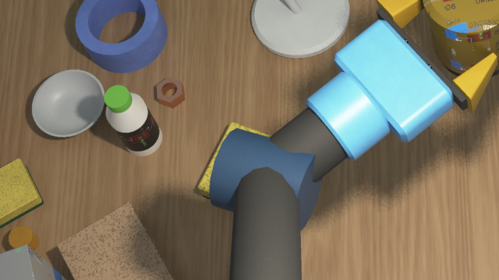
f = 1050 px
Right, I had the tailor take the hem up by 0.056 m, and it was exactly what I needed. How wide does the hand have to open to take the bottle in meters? About 0.047 m.
